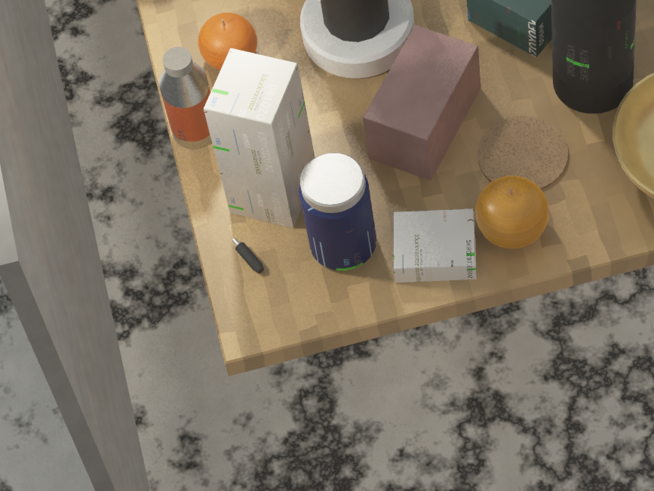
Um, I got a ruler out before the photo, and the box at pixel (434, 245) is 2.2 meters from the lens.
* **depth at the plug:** 2.22 meters.
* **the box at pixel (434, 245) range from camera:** 2.2 meters.
